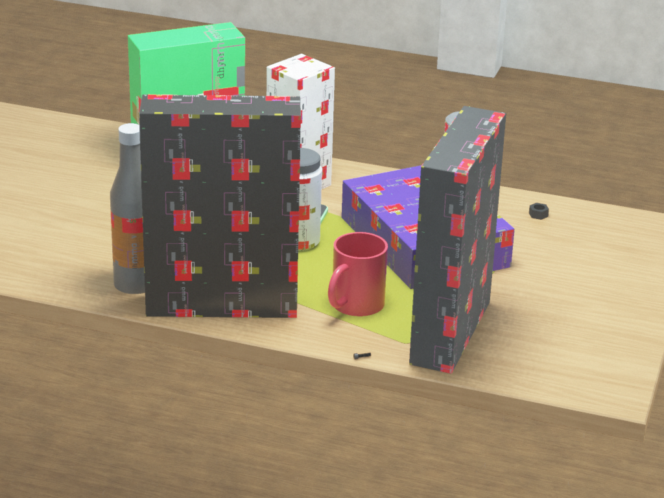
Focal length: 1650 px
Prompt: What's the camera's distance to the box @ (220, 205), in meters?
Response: About 2.08 m

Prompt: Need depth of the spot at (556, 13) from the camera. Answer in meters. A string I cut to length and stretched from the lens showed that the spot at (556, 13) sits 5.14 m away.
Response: 5.14 m

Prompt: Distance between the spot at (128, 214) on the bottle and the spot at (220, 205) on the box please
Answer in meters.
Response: About 0.14 m

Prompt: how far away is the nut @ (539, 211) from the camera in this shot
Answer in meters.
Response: About 2.42 m

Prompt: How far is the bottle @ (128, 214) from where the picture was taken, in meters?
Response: About 2.15 m

